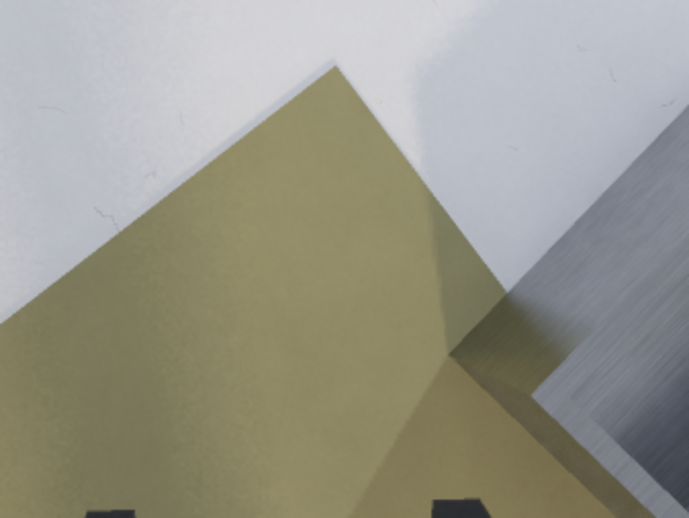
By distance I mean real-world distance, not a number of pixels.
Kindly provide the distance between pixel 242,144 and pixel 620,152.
~15.4cm
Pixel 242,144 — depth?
~28.5cm
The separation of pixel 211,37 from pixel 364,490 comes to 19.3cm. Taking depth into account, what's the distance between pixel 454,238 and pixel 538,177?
~4.3cm
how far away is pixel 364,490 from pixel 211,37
19.3cm
